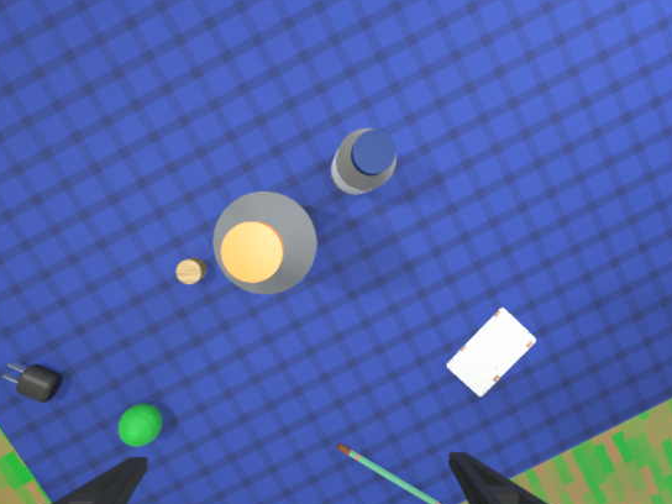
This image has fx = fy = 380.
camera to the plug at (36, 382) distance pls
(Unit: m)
0.356

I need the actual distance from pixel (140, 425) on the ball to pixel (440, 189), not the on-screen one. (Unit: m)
0.373

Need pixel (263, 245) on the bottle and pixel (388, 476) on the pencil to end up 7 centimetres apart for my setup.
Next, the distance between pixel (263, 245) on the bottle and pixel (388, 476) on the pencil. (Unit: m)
0.345

